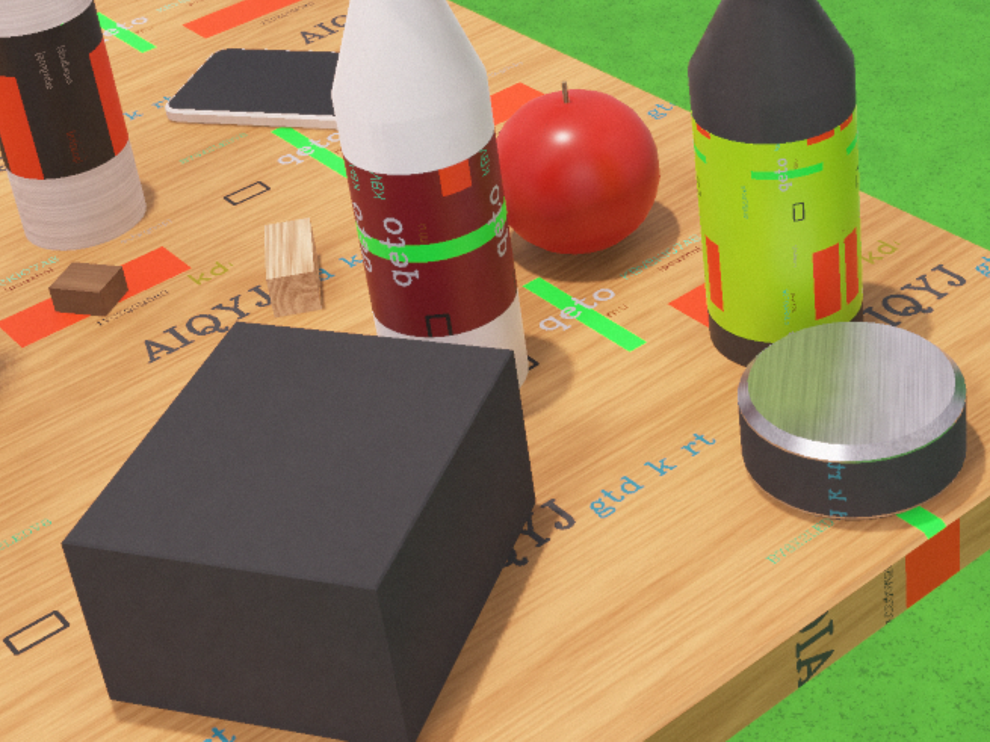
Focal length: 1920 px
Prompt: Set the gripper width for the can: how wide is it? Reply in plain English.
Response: 82 mm, roughly.

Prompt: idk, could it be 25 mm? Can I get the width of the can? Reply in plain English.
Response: It measures about 82 mm.

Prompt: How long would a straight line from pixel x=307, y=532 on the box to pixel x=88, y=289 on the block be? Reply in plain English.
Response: About 295 mm.

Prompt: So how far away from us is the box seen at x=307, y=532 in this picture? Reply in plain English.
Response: The depth is 617 mm.

